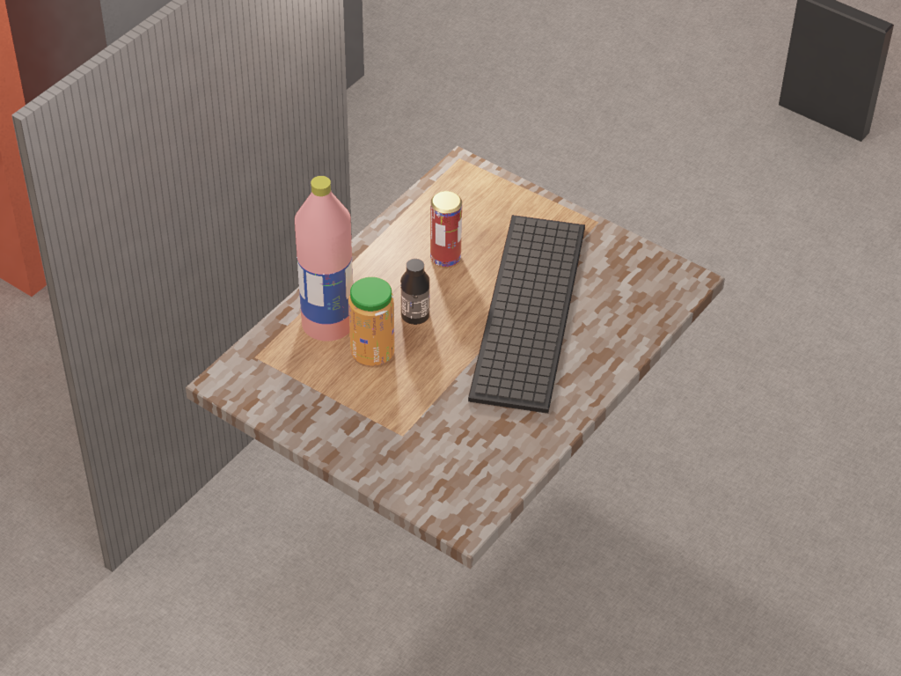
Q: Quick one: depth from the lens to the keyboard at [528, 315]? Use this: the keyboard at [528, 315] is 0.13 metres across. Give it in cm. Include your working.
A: True size ≈ 13.0 cm (your figure)
Edge pixels: (490, 306), (566, 321)
Size in pixels = √((566 - 490)² + (321 - 306)²) = 77 px
Focal length ≈ 1880 px
Distance = focal length · true size / size in pixels = 1880 · 13.0 / 77 = 317.4 cm
